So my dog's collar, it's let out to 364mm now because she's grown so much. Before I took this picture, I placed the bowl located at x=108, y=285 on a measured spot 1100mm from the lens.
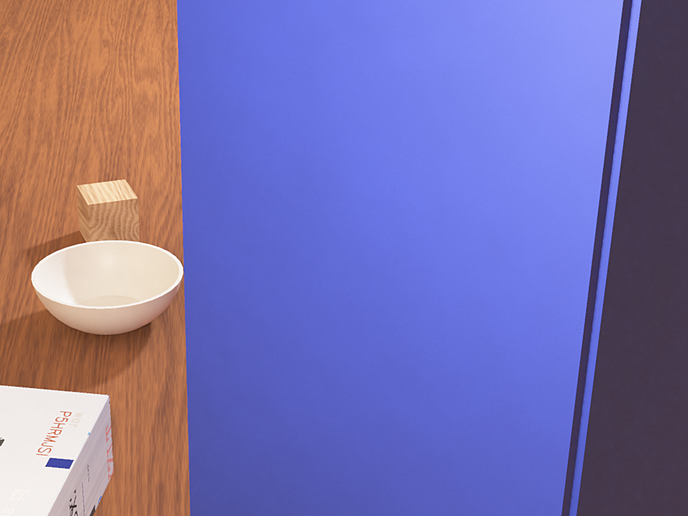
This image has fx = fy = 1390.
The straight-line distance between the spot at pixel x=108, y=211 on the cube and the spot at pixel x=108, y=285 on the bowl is 92mm.
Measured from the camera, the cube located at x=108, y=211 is 1168mm away.
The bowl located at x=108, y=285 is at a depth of 1100mm.
